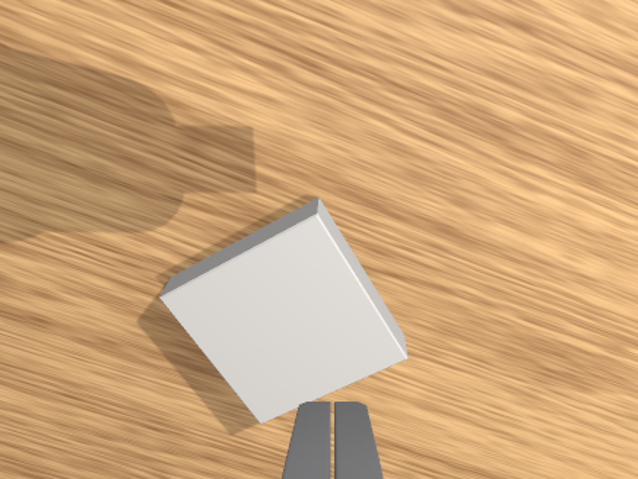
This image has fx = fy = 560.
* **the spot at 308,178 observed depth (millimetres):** 235
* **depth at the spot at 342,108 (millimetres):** 222
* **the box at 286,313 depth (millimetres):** 239
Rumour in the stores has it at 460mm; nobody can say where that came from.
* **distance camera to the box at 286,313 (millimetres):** 239
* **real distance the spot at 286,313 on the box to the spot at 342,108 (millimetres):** 88
